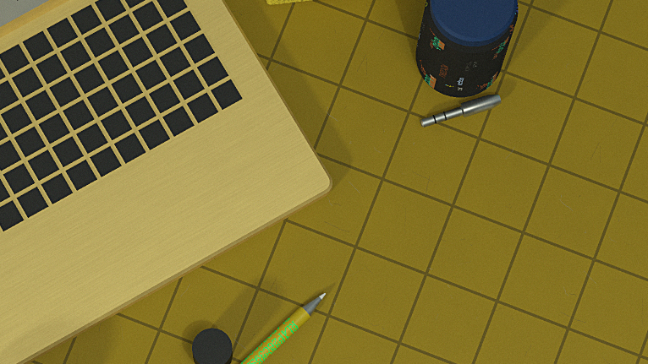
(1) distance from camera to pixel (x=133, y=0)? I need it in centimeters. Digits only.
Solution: 183
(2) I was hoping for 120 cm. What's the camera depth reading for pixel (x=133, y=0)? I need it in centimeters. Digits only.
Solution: 183
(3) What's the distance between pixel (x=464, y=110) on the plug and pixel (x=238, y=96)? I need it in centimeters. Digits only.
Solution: 15
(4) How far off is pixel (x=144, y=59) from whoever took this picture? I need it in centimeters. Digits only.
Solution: 182
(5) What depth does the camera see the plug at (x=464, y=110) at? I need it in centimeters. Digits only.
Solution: 182
